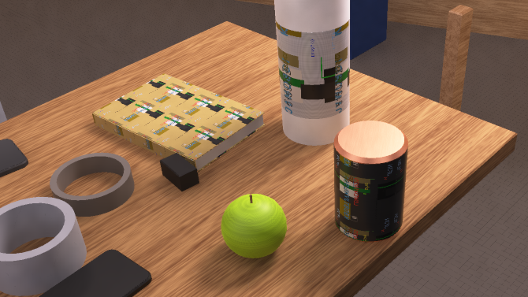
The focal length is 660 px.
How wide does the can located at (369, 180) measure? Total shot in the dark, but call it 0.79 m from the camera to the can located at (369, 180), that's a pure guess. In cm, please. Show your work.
Distance ≈ 67.0 cm
Opposite edges: (334, 181), (405, 181)
Size in pixels = 405 − 334 = 71 px
Physical size = distance × size in pixels / focal length = 67.0 × 71 / 660 = 7.2 cm
